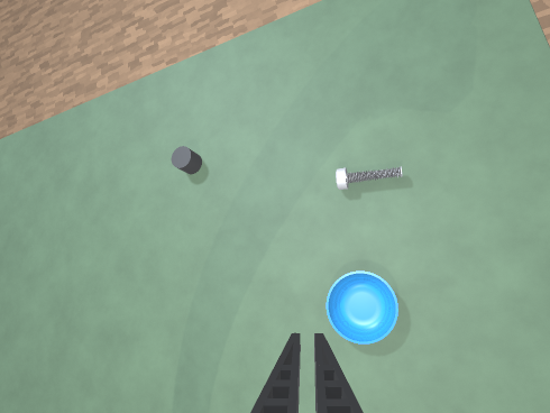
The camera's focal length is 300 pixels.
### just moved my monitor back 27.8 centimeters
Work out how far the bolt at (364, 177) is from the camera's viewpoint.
Approx. 41.3 centimeters.

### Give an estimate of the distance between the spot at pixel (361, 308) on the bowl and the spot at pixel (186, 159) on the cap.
Approx. 36.6 centimeters.

